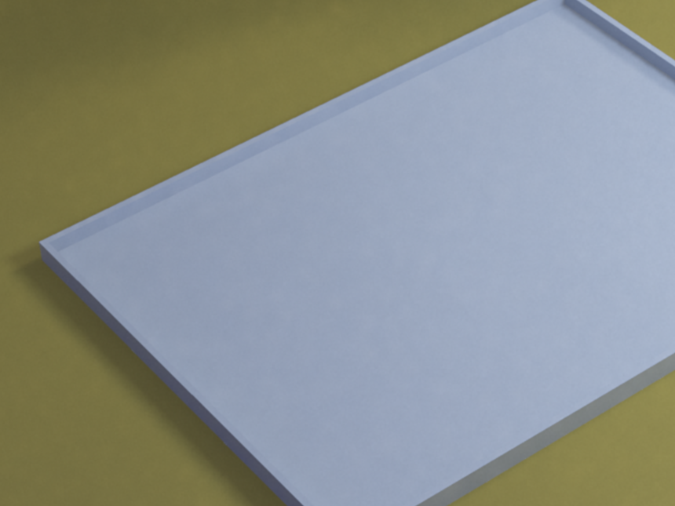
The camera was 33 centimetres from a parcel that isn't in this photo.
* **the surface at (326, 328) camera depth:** 98 centimetres
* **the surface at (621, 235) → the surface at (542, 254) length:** 4 centimetres
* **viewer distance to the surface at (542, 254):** 101 centimetres
